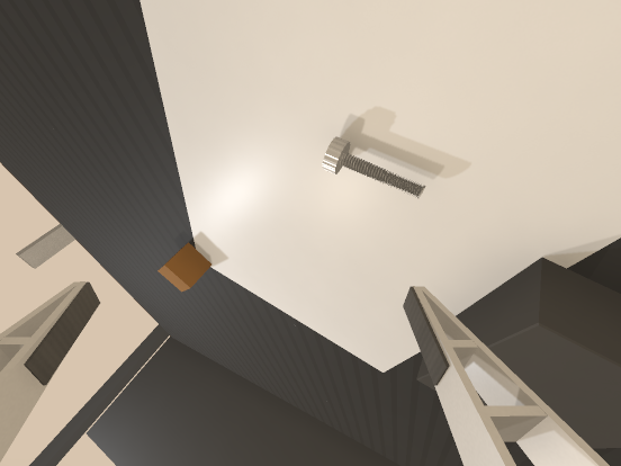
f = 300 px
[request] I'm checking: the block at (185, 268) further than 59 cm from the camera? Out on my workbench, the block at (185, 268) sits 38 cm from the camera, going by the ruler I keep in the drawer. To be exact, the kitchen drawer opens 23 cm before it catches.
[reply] No.
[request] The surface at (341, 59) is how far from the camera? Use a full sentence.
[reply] The camera sees the surface at (341, 59) at a depth of 15 cm.
